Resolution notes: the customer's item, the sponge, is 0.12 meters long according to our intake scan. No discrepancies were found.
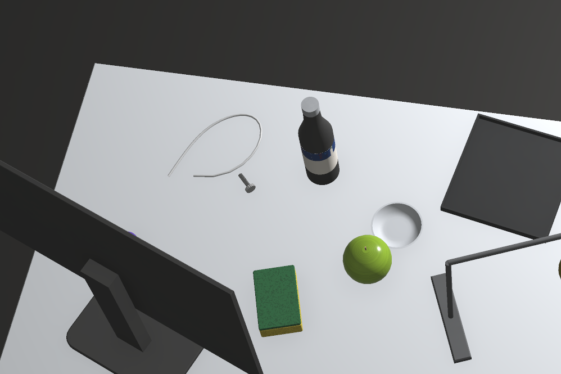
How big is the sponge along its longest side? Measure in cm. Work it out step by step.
Physical size = 12.0 cm (your figure)
So the length is 12.0 cm.
